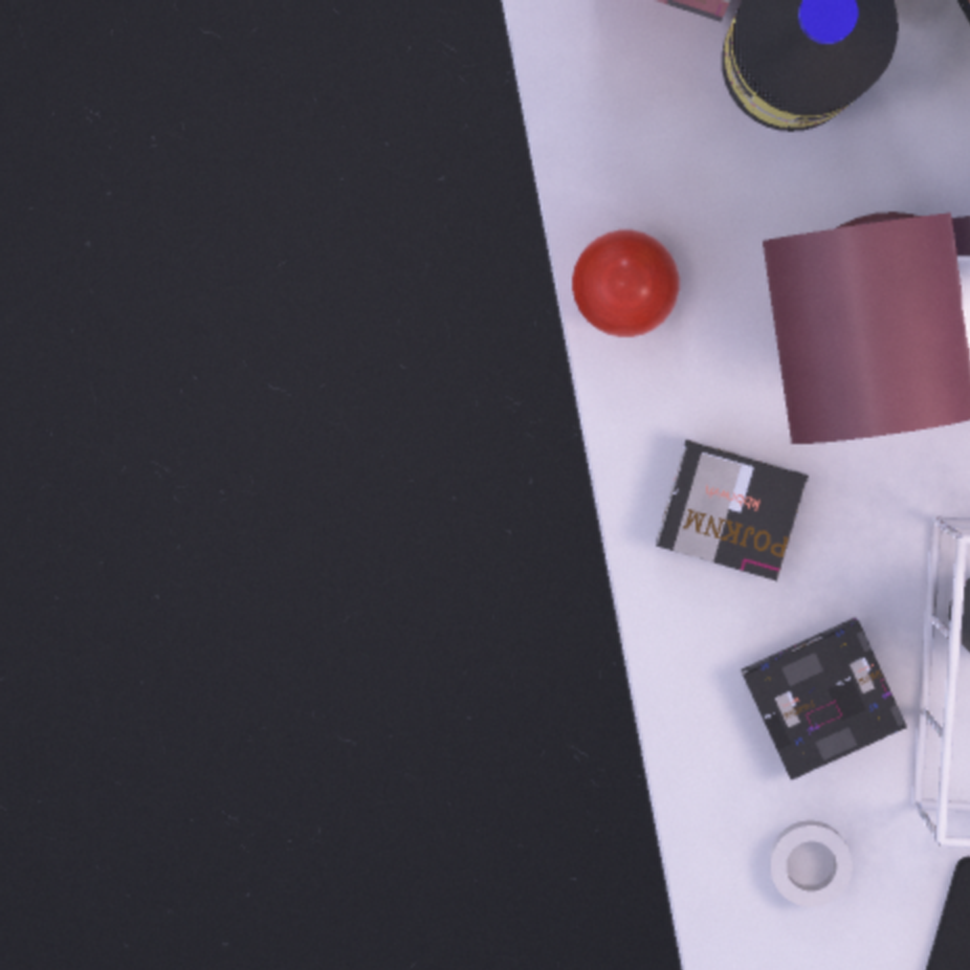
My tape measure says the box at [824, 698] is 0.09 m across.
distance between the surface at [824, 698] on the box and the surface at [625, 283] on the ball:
0.33 m.
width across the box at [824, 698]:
0.09 m.
